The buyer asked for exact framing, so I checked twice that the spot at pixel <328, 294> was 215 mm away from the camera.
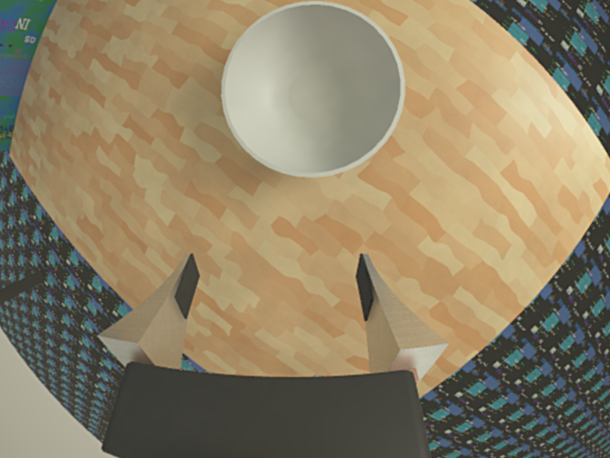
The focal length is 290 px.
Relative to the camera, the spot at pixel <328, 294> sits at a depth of 215 mm.
